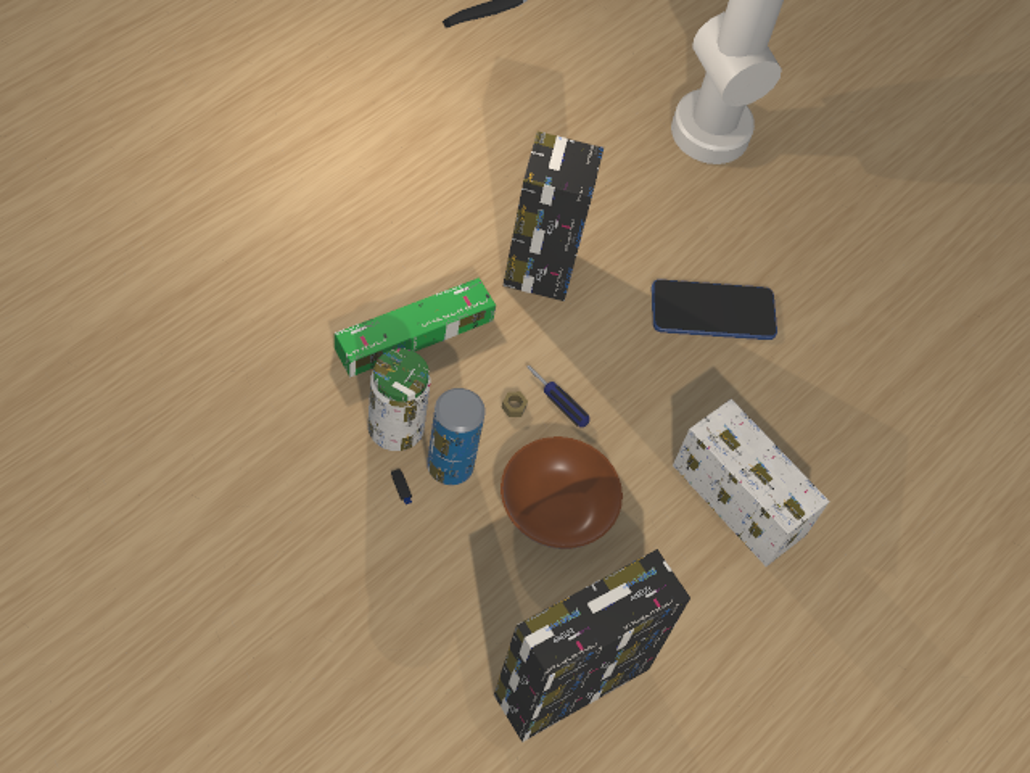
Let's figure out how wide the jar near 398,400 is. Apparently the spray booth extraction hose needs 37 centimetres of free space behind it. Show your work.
Depth ≈ 159.5 cm
Opposite edges: (371, 398), (427, 402)
Size in the image = √((427 − 371)² + (402 − 398)²) = 56 px
Focal length ≈ 1500 px
True size = depth × size in the image ÷ focal length = 159.5 × 56 ÷ 1500 = 6.0 cm
